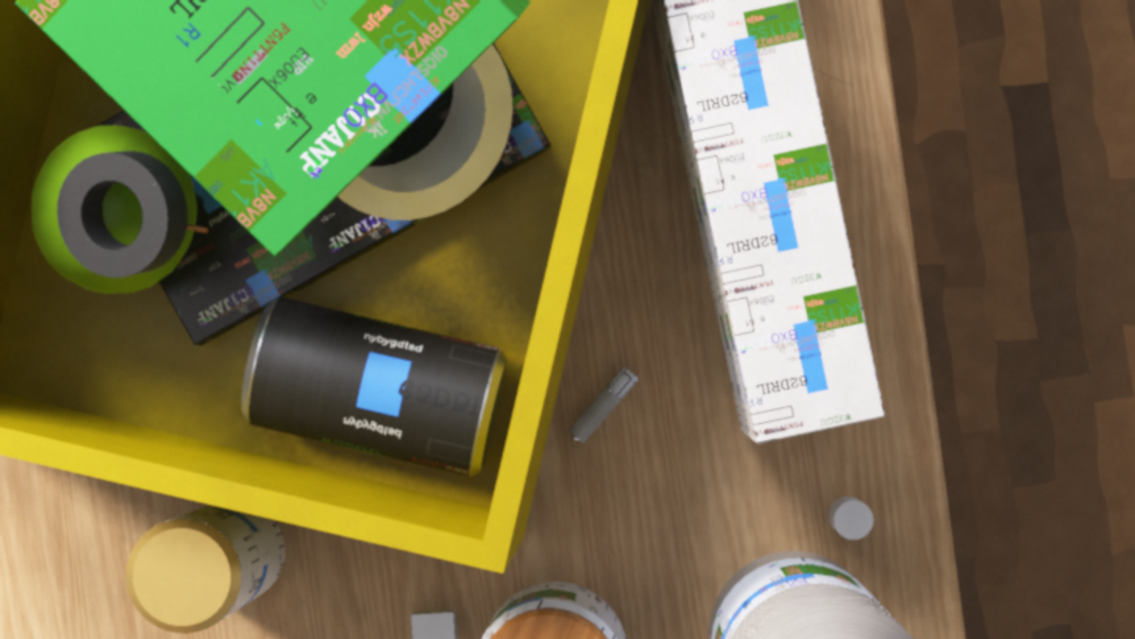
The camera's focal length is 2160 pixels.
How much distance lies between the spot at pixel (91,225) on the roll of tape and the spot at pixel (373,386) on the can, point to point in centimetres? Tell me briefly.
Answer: Roughly 15.3 centimetres.
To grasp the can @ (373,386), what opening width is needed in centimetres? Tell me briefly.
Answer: 6.5 centimetres or so.
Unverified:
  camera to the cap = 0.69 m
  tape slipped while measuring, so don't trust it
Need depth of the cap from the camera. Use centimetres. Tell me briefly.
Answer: Estimated at 109 centimetres.
